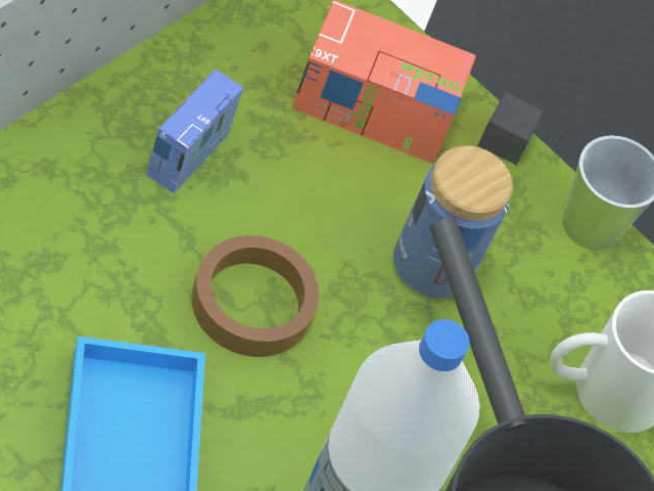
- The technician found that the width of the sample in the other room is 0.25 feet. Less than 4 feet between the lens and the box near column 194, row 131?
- No.
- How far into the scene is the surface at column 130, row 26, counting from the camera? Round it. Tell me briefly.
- 6 feet, roughly.
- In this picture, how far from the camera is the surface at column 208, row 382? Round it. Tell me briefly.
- Around 6 feet.
